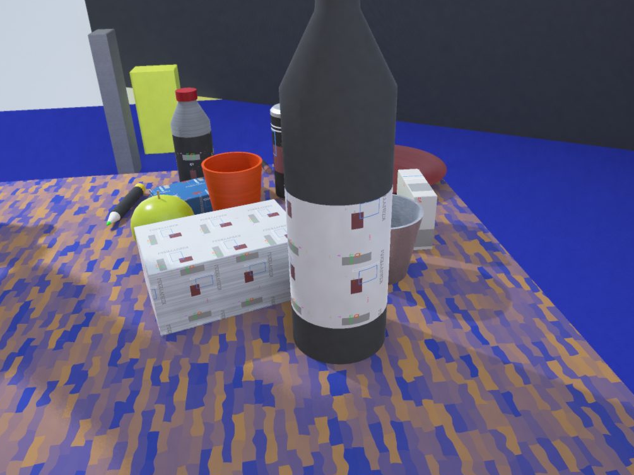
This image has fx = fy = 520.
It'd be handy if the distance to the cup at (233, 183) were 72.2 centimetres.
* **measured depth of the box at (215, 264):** 49.3 centimetres
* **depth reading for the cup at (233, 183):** 60.9 centimetres
